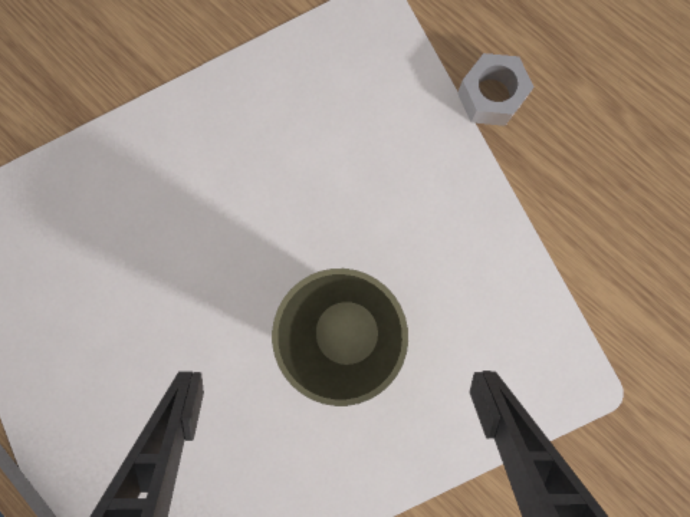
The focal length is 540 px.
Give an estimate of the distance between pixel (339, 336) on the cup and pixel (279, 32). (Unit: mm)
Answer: around 217 mm
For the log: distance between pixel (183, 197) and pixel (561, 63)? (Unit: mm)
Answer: around 271 mm
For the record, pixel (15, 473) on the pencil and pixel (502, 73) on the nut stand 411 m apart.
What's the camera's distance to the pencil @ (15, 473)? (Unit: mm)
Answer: around 341 mm
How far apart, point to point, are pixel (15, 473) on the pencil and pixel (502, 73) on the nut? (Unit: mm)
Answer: I think there's been a mix-up: it looks like 411 mm, not 411 m.
